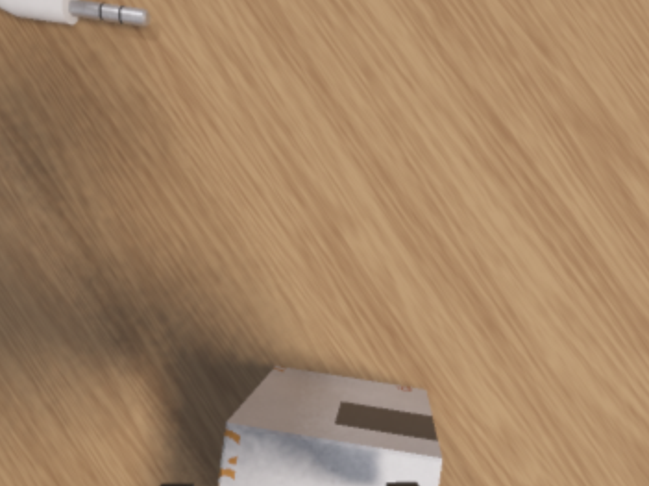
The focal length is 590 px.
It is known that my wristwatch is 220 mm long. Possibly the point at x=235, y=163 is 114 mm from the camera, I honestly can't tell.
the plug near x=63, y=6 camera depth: 221 mm
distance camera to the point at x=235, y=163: 225 mm
